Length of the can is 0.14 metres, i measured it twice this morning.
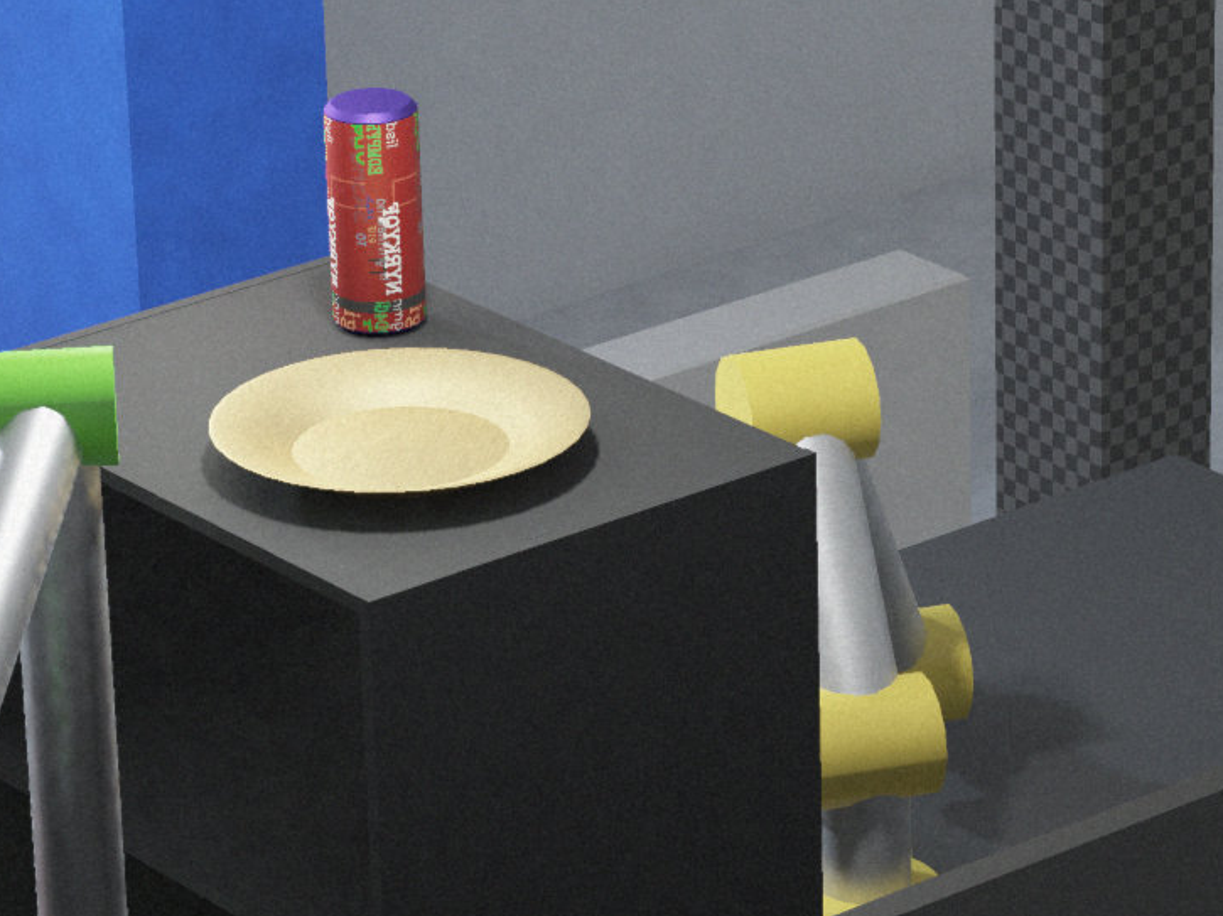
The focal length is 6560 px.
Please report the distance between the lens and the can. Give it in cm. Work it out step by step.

Actual size ≈ 14.0 cm (from the question)
Edges: (370, 88), (380, 336)
Size in pixels = √((380 − 370)² + (336 − 88)²) = 248 px
Distance from the camera = focal length × actual size ÷ size in pixels = 6560 × 14.0 ÷ 248 = 370.3 cm
